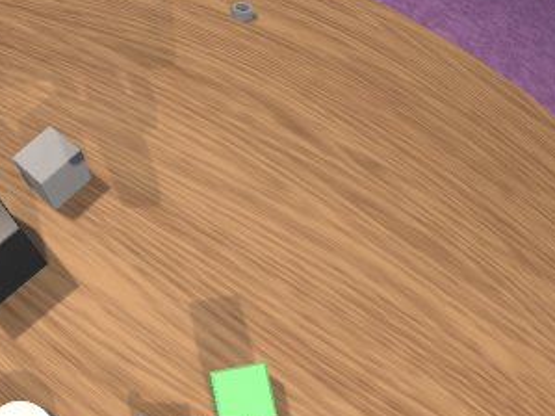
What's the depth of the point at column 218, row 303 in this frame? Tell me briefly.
About 248 mm.
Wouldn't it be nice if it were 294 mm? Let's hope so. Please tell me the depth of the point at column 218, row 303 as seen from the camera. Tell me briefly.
Estimated at 248 mm.
